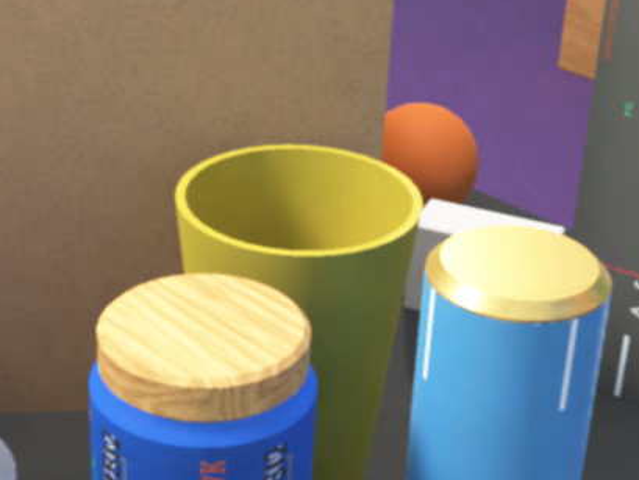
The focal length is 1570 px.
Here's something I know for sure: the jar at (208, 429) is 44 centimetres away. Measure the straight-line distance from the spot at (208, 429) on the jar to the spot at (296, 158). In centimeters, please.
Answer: Approx. 15.2 centimetres.
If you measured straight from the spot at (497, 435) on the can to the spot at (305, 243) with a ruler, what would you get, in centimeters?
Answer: Approx. 14.9 centimetres.
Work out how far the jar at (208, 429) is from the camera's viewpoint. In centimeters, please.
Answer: 44 centimetres.
